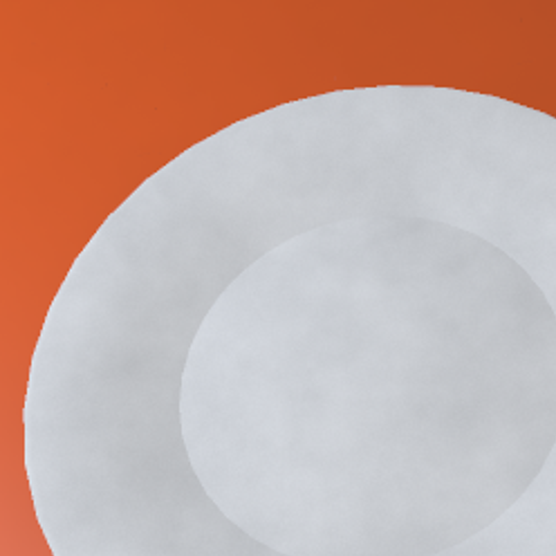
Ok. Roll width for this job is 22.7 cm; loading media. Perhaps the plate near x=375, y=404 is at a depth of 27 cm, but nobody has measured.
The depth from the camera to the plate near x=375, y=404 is 39.3 cm.
